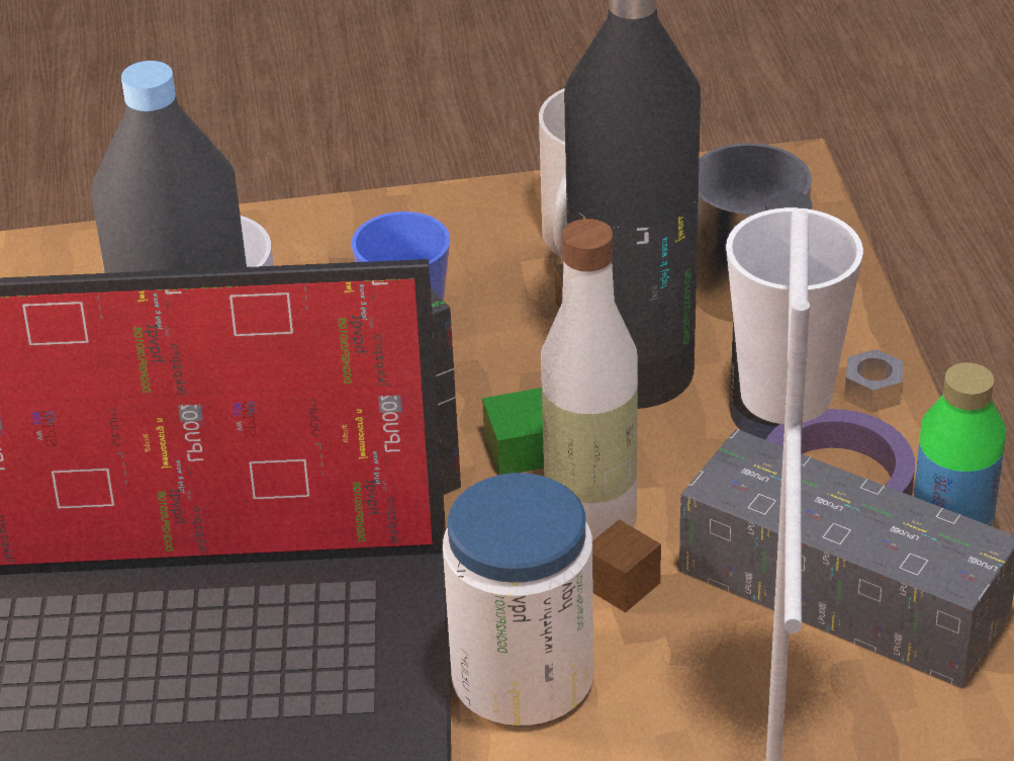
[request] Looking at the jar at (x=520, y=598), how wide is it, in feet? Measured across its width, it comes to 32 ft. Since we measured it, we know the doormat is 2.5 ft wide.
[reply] Roughly 0.3 ft. The 32 ft figure must have the wrong number or unit.
